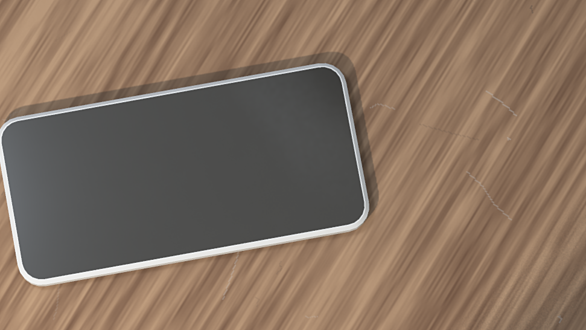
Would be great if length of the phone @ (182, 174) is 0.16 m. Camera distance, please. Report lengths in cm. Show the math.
Real size ≈ 14.7 cm
Endpoints: (7, 205), (357, 143)
Size in pixels = √((357 − 7)² + (205 − 143)²) = 355 px
Focal length ≈ 2980 px
Depth = focal length × real size / size in pixels = 2980 × 14.7 / 355 = 123.4 cm
